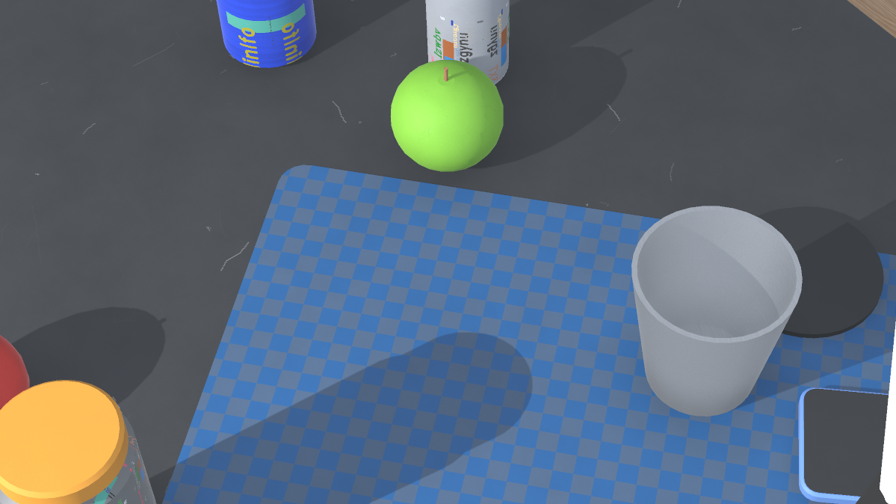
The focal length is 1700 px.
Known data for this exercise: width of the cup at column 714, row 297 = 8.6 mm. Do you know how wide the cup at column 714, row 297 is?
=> About 8.6 cm, going by the photo. Is 8.6 mm a typo?
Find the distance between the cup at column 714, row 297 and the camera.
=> 97.7 cm
